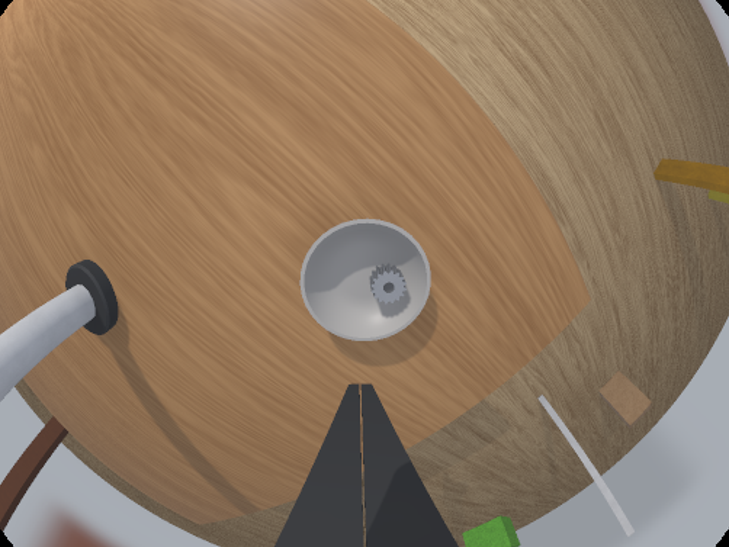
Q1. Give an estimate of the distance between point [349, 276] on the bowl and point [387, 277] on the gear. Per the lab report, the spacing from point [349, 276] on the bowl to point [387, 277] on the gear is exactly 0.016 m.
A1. 0.016 m

